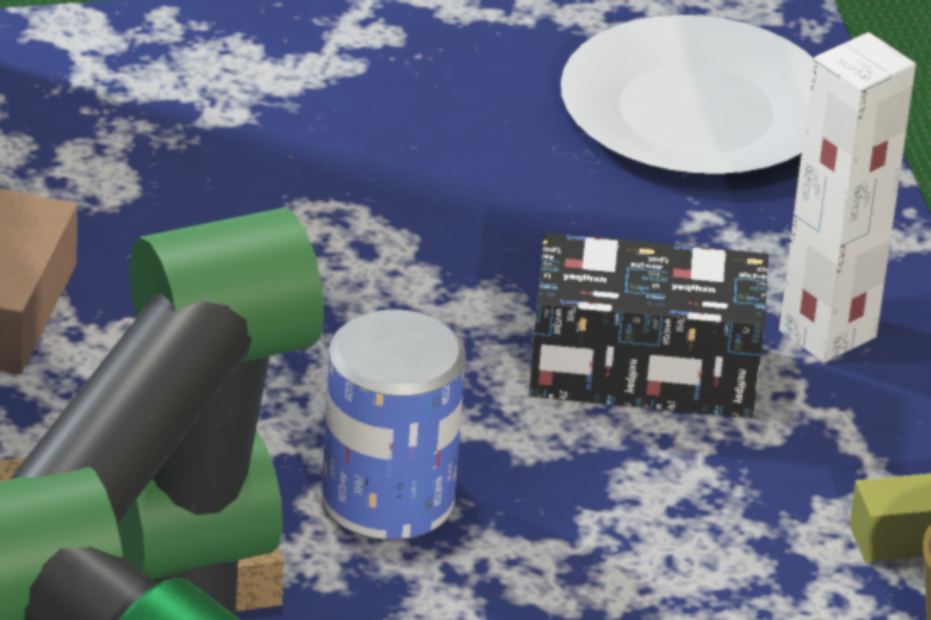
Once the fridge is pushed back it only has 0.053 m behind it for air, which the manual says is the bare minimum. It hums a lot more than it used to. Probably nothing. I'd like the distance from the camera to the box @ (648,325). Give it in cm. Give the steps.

Actual span ≈ 12.6 cm
Opposite edges: (537, 314), (761, 335)
Span in the image = √((761 − 537)² + (335 − 314)²) = 225 px
Focal length ≈ 5140 px
Distance = focal length × actual span ÷ span in the image = 5140 × 12.6 ÷ 225 = 287.8 cm
